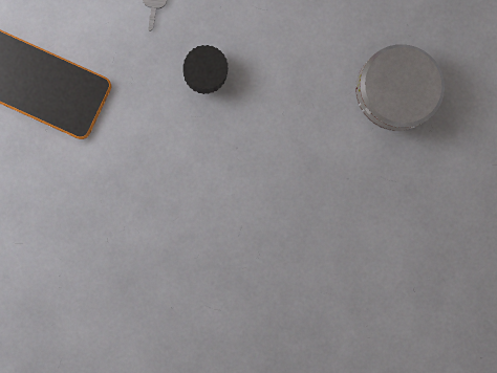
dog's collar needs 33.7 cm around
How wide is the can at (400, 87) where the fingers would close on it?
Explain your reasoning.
Distance from the camera ≈ 91.3 cm
Edge pixels: (369, 119), (431, 57)
Apparent size = √((431 - 369)² + (119 - 57)²) = 88 px
Focal length ≈ 910 px
Physical size = distance from the camera × apparent size / focal length = 91.3 × 88 / 910 = 8.8 cm
